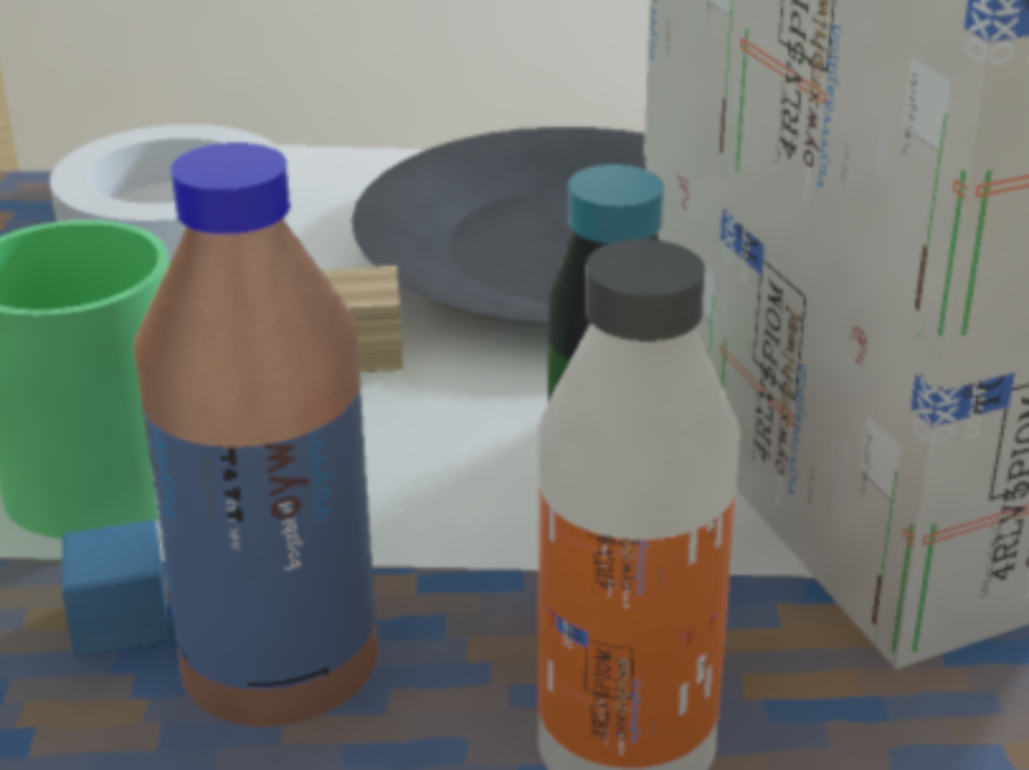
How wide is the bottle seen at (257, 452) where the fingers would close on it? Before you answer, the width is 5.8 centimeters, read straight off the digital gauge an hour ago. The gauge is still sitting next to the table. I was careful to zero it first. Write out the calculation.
Real size = 5.8 cm (your figure)
Answer: 5.8 cm
